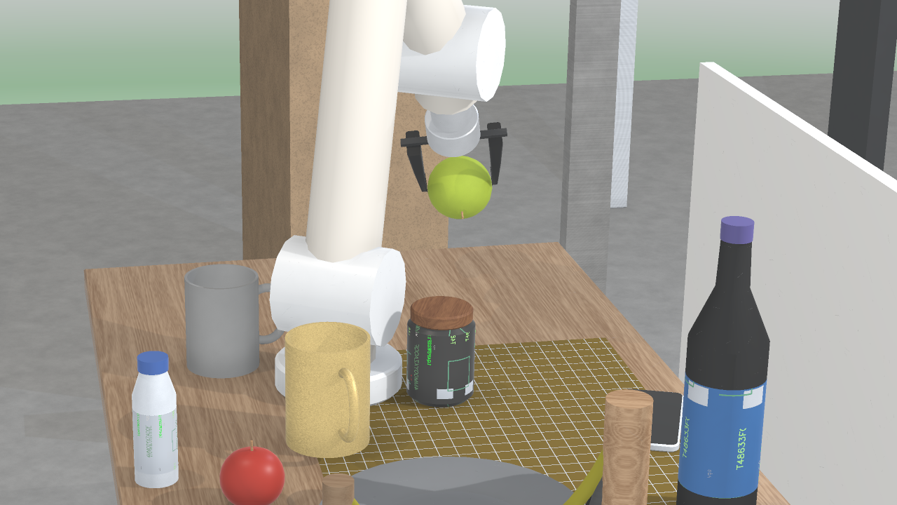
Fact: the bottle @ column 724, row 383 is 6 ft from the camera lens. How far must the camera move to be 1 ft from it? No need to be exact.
That comes to 5 ft.
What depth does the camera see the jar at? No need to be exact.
The camera is 7 ft from the jar.
